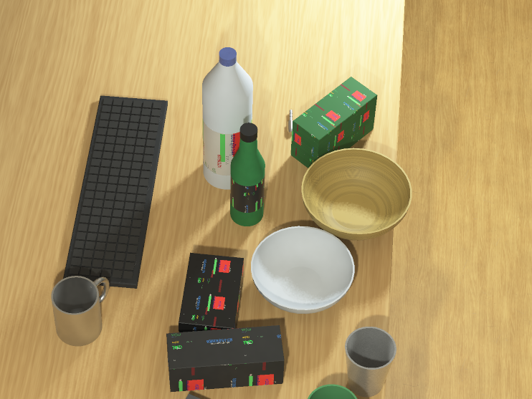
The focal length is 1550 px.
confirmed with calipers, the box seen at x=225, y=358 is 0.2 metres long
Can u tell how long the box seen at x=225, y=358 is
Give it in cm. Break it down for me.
Actual size = 20.0 cm (given)
Answer: 20.0 cm
